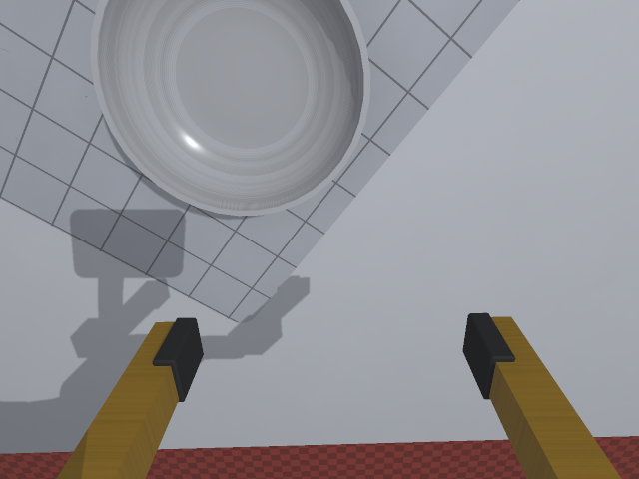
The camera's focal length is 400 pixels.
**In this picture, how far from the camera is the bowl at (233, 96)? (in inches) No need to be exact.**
Around 8 inches

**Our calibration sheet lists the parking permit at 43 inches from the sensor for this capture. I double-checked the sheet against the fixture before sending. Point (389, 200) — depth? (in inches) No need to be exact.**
Around 10 inches

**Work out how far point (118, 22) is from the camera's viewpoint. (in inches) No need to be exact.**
Around 7 inches

